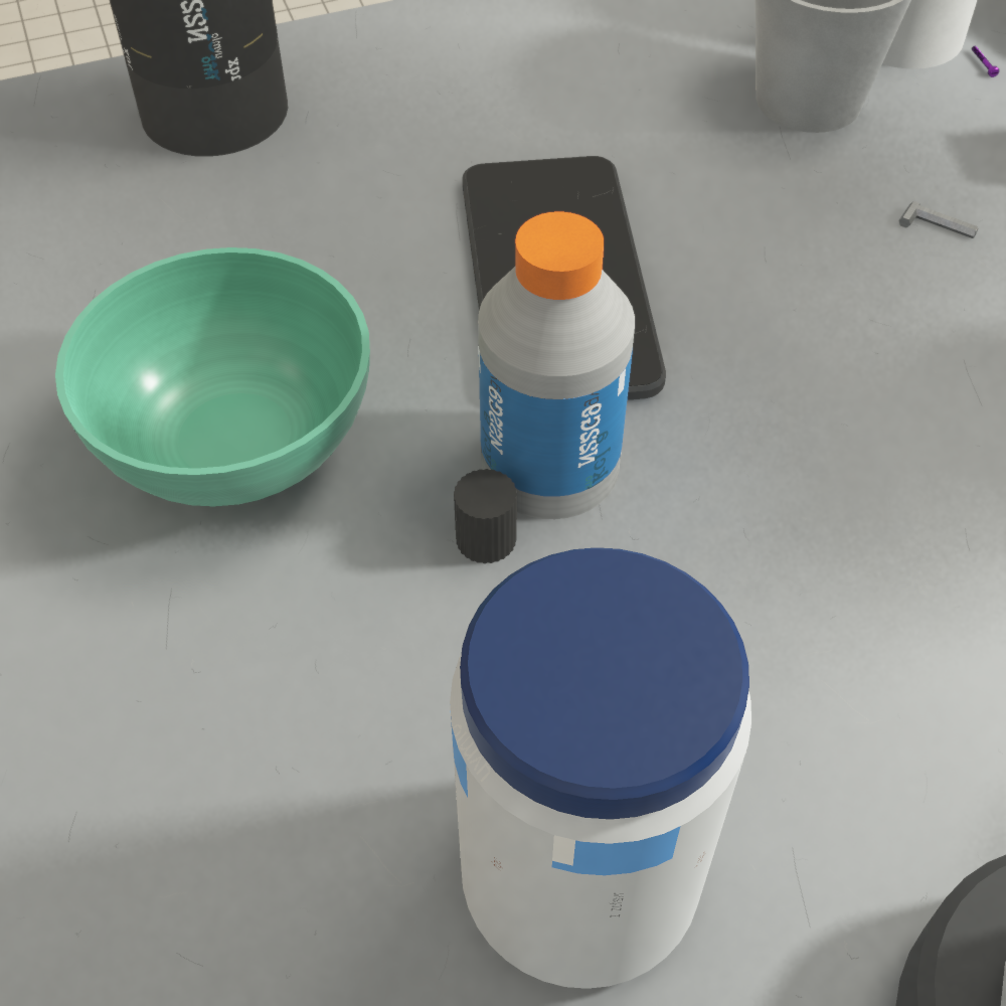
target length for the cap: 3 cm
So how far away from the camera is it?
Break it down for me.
True size ≈ 3.7 cm
Edge pixels: (485, 469), (485, 562)
Apparent size = 562 - 469 = 93 px
Focal length ≈ 1330 px
Distance = focal length × true size / apparent size = 1330 × 3.7 / 93 = 52.9 cm
